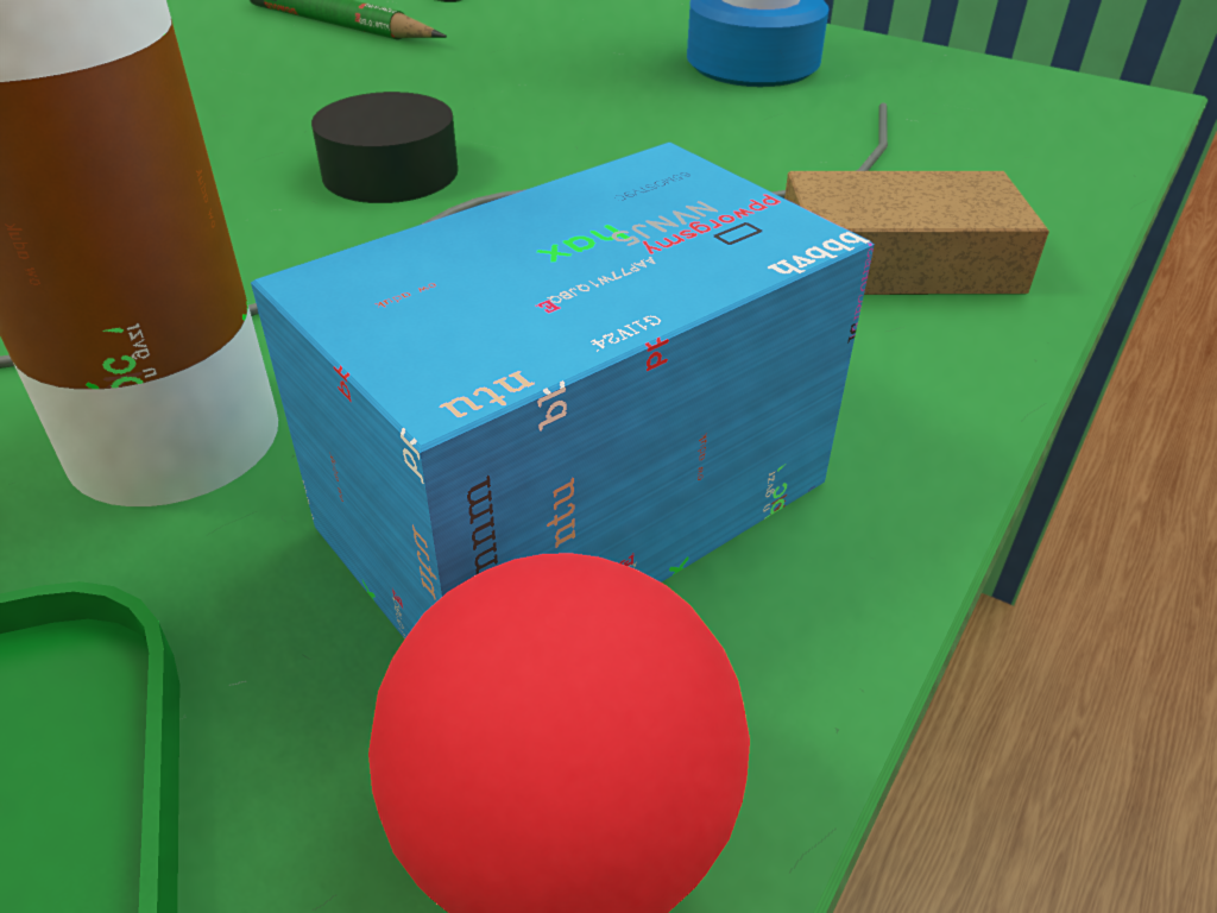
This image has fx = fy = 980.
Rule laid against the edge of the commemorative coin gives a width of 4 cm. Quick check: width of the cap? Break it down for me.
Distance from the camera ~ 40.4 cm
Opposite edges: (317, 155), (454, 139)
Apparent span = sqrt((454 - 317)**2 + (155 - 139)**2) = 138 px
Actual span = distance from the camera * apparent span / focal length = 40.4 * 138 / 980 = 5.7 cm
